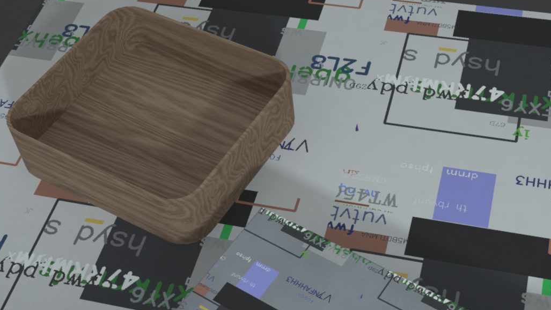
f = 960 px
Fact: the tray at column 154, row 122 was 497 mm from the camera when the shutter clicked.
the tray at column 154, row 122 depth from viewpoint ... 497 mm
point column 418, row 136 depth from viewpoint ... 479 mm
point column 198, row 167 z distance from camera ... 474 mm
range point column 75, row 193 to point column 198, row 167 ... 61 mm
